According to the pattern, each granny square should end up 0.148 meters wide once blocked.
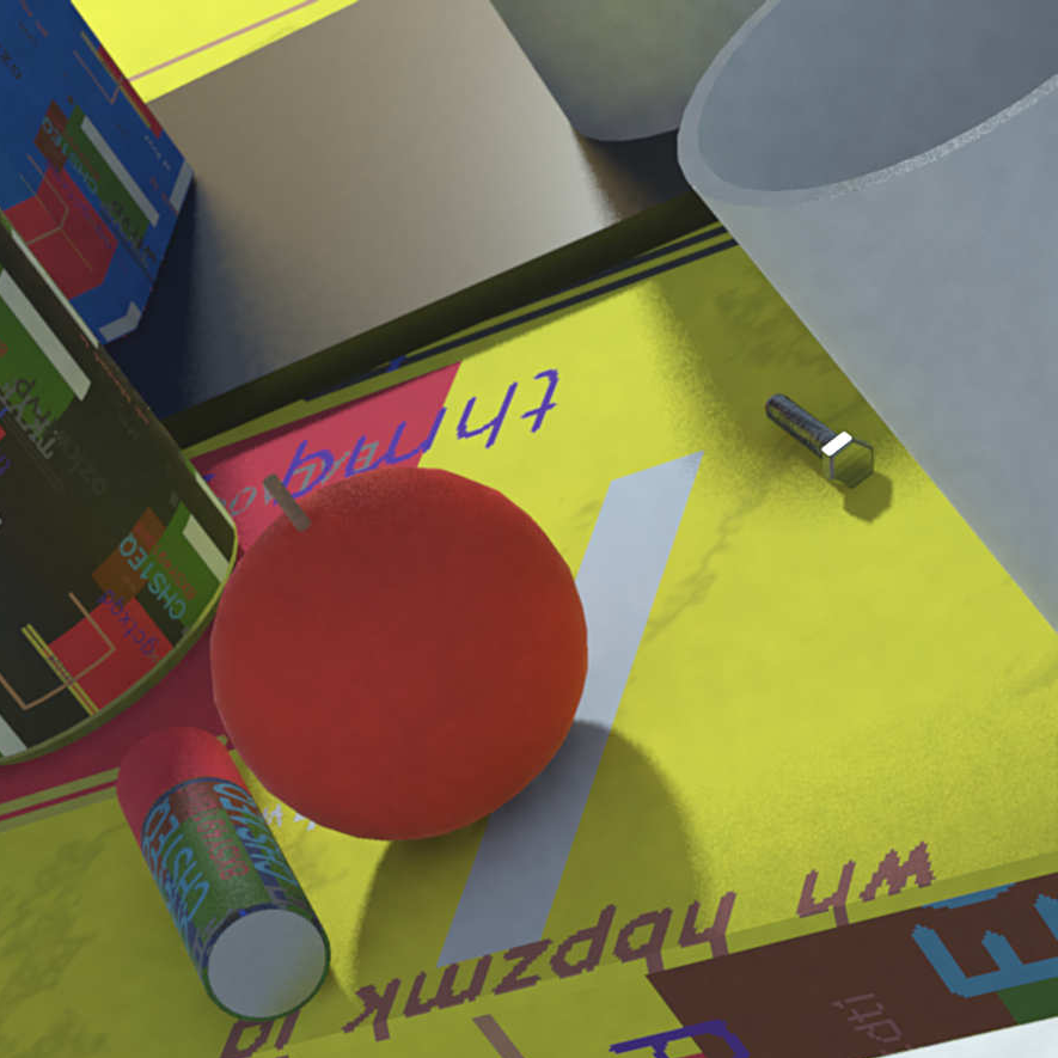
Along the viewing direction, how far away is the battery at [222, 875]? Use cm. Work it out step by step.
Physical size ≈ 2.0 cm
Endpoints: (165, 901), (278, 844)
Size in the image = √((278 − 165)² + (901 − 844)²) = 127 px
Focal length ≈ 3790 px
Depth = focal length × physical size ÷ size in the image = 3790 × 2.0 ÷ 127 = 59.7 cm
